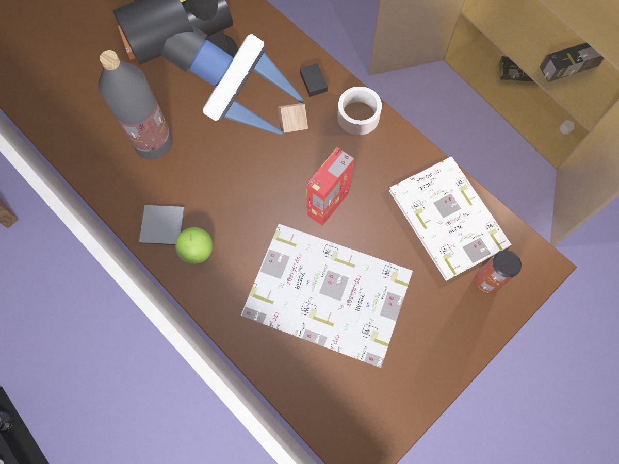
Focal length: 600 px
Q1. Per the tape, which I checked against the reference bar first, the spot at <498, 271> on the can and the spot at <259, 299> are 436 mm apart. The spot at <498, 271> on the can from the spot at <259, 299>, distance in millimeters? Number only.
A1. 436

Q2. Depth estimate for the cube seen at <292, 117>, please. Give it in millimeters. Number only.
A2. 864

